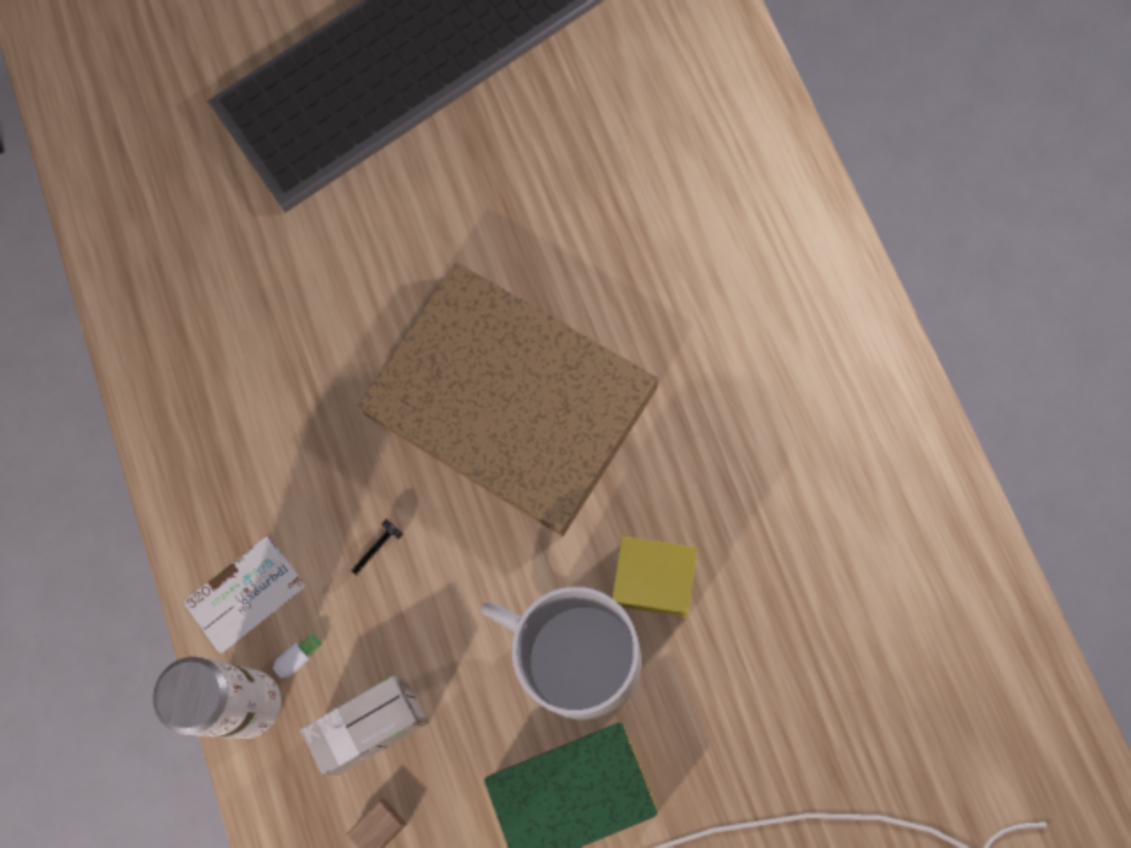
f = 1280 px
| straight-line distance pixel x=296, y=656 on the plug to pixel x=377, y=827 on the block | 147 mm |
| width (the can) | 52 mm |
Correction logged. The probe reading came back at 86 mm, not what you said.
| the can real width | 86 mm |
